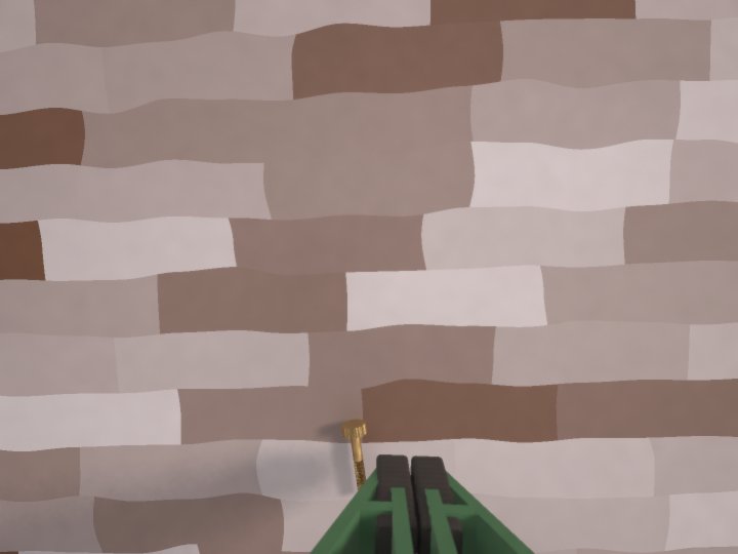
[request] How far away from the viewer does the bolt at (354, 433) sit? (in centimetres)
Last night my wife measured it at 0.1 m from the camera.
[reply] I'll go with the given 10 centimeters.
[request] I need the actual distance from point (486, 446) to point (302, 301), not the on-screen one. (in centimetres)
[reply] Straight line: 5.5 centimeters.
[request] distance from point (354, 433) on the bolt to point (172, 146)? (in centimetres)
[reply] Straight line: 7.7 centimeters.
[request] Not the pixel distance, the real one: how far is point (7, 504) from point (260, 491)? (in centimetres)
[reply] It comes to 6.3 centimeters.
